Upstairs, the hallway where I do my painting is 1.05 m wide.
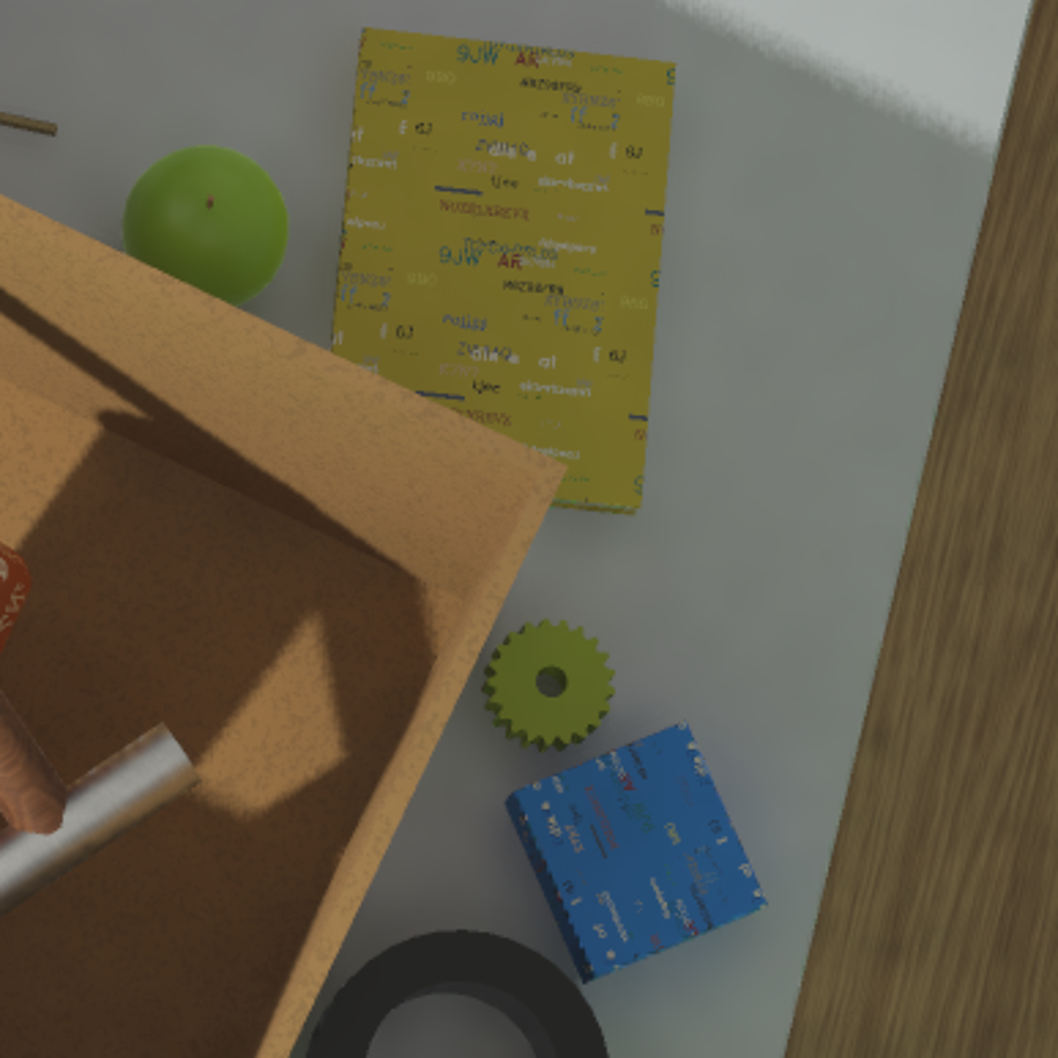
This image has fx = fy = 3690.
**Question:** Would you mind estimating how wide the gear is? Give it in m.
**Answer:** Roughly 0.05 m.

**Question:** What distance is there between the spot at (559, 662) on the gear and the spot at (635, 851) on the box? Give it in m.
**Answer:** Looks like 0.08 m.

